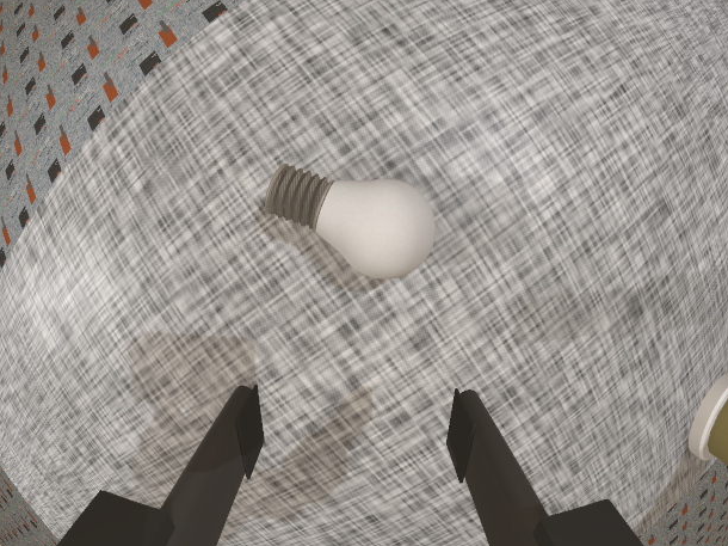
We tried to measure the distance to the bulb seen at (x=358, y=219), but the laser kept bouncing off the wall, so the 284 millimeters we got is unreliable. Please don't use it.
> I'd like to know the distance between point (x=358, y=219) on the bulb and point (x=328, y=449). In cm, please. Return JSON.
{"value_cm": 14.4}
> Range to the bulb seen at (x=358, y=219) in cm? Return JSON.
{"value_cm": 13.7}
